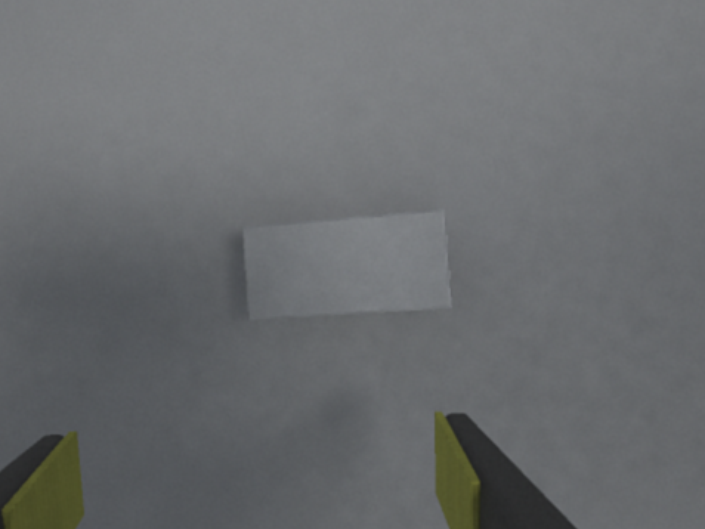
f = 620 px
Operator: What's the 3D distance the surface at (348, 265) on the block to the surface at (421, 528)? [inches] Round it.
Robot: 3 inches.
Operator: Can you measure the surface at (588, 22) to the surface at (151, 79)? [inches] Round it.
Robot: 5 inches.
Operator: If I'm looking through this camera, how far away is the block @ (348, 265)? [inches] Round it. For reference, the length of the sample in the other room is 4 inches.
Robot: 6 inches.
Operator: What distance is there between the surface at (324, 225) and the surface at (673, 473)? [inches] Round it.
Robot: 4 inches.
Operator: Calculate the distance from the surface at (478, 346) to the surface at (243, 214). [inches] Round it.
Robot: 3 inches.
